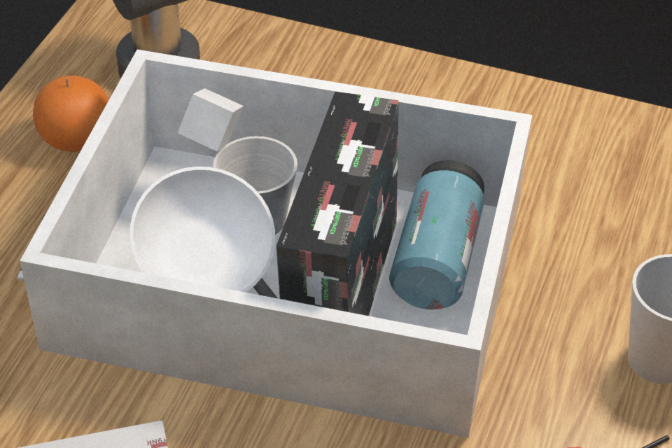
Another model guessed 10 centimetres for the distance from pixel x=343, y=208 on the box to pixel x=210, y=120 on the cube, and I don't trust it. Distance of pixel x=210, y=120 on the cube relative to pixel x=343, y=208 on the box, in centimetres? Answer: 21
